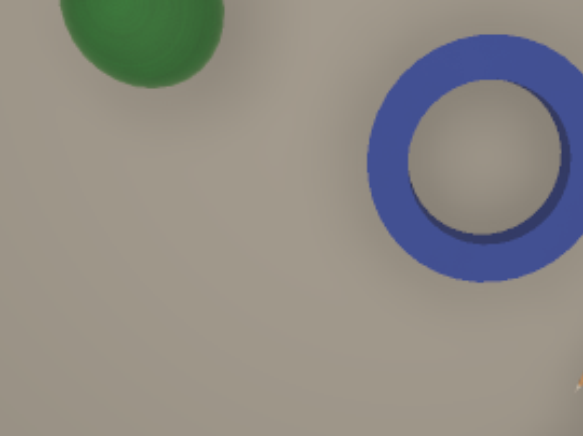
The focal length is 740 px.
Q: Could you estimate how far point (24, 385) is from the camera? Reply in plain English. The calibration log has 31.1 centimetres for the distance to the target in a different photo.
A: It's roughly 42.8 centimetres from the lens.
